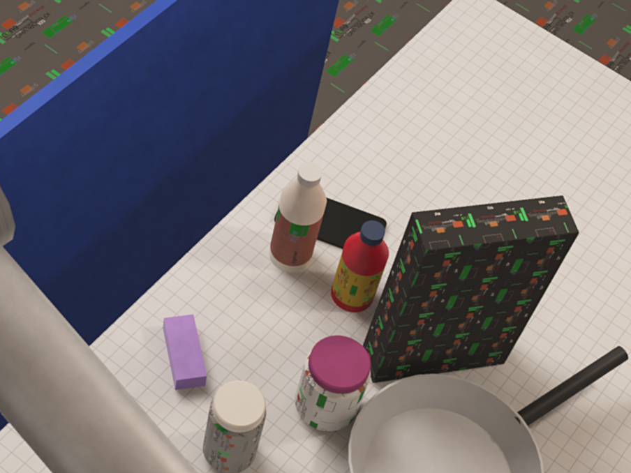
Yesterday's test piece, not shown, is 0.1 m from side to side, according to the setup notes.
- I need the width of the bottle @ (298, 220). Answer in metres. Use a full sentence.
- The span of the bottle @ (298, 220) from edge to edge is 0.06 m.
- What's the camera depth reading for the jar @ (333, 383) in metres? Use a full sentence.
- The jar @ (333, 383) sits 1.42 m from the camera.
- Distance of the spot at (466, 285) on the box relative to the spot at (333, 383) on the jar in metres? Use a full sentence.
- The segment joining the spot at (333, 383) on the jar and the spot at (466, 285) on the box has a length of 0.19 m.
